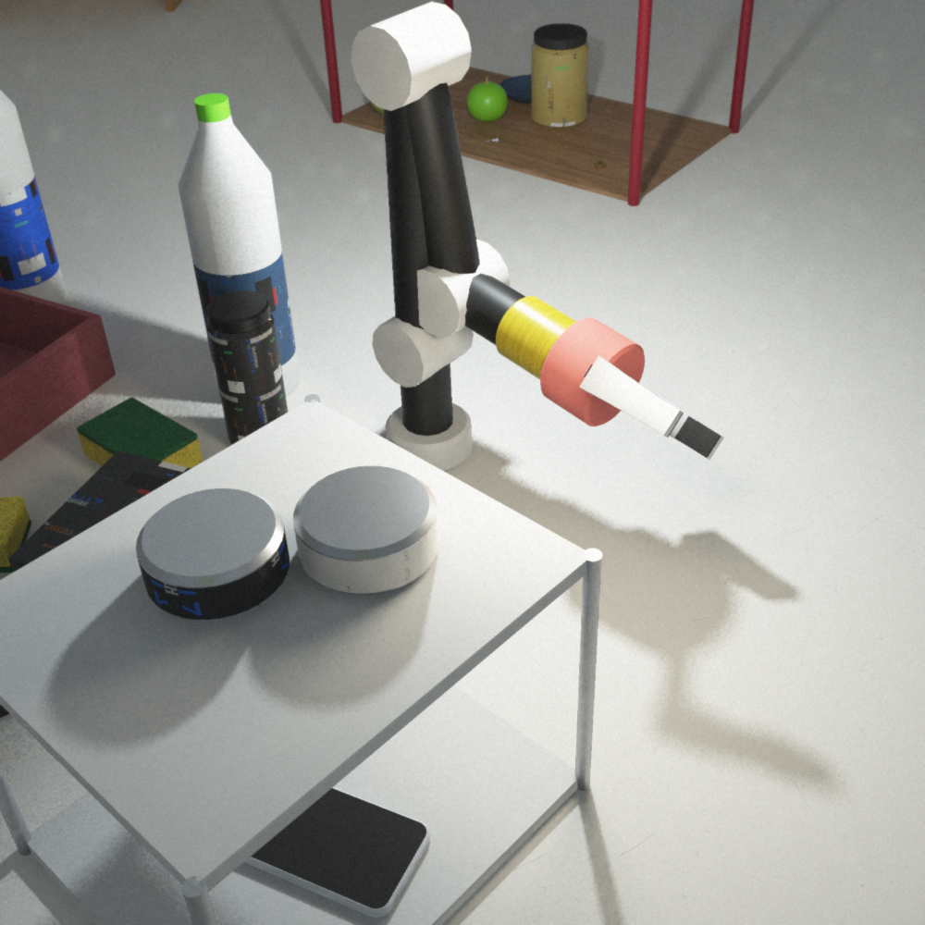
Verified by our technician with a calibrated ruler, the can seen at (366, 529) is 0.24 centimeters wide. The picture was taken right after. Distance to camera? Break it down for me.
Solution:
0.24 centimeters can't be right, so I'll go by the picture.
Actual size: about 8.1 cm
Edges: (296, 537), (437, 522)
Size in the image = sqrt((437 - 296)^2 + (537 - 522)^2) = 142 px
Focal length: about 1170 px
Distance from the camera = focal length * actual size / size in the image = 1170 * 8.1 / 142 = 66.7 cm
